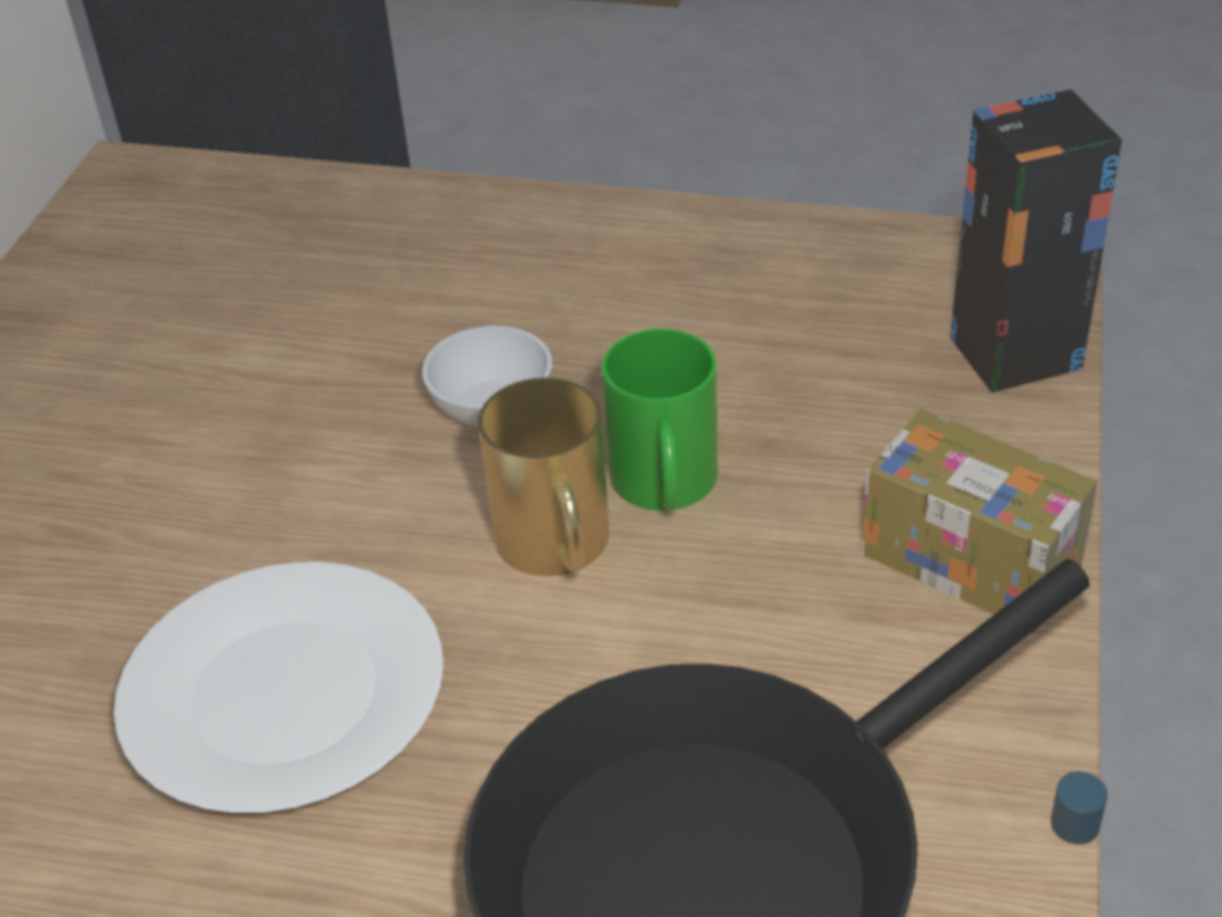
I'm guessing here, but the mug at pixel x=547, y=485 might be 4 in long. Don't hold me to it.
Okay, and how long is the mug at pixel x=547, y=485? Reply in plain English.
Approximately 5 in.
